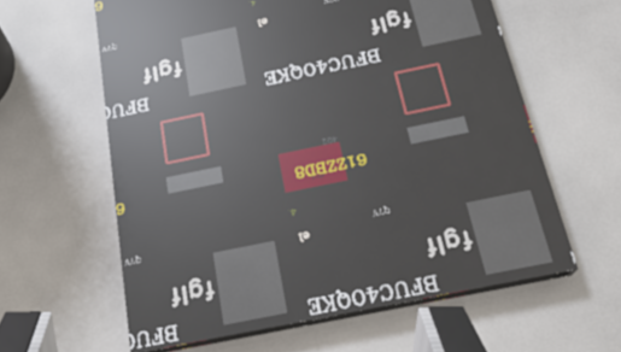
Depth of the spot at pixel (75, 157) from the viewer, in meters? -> About 0.287 meters
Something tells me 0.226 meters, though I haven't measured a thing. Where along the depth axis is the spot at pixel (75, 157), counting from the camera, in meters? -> About 0.287 meters
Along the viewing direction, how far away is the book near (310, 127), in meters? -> About 0.275 meters
